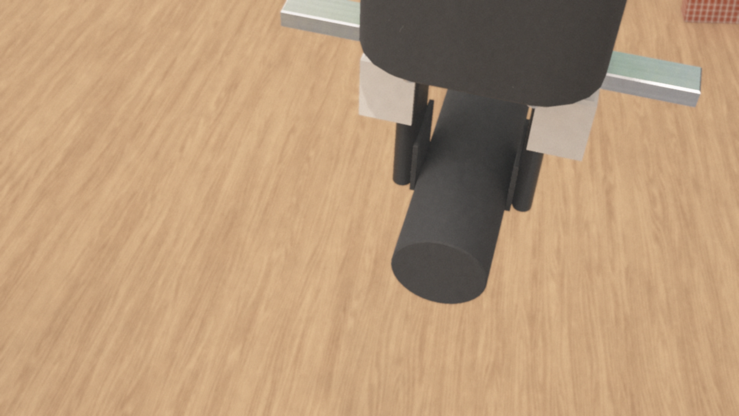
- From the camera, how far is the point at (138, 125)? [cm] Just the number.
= 243.4
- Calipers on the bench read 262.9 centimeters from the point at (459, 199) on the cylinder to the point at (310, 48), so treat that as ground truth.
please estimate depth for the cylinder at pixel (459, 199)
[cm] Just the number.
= 29.9
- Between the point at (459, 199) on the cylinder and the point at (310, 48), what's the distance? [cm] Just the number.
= 262.9
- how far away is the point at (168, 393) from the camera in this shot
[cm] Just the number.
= 177.8
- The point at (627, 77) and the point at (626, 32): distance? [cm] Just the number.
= 275.3
